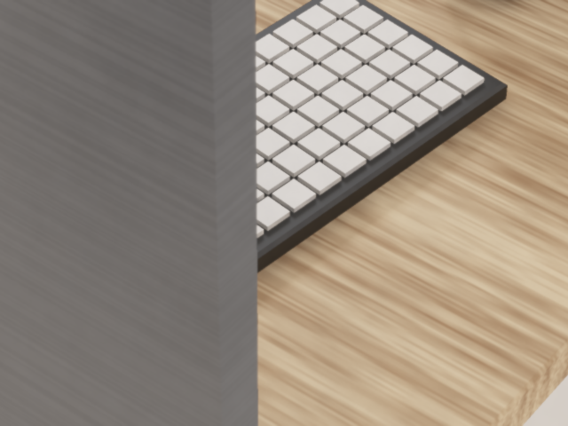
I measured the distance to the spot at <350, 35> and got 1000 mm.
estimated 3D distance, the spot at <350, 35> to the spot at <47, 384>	386 mm
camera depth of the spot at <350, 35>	1000 mm
